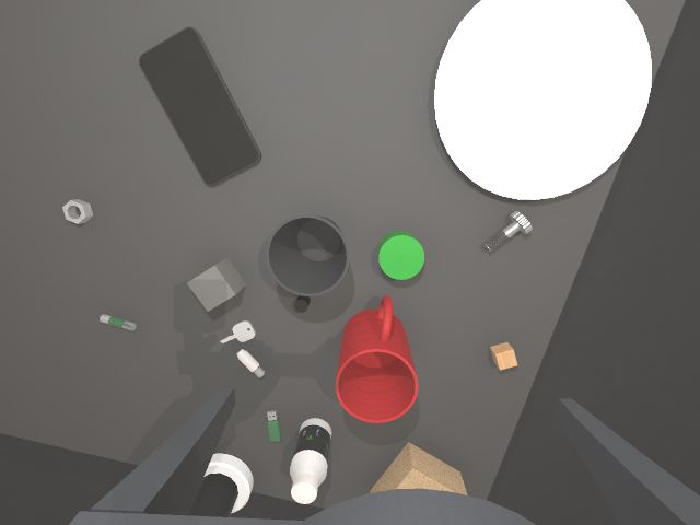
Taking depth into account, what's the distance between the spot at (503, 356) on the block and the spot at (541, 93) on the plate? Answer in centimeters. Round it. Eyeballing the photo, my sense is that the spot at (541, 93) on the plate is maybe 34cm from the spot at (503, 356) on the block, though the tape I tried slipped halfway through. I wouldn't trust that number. About 31cm
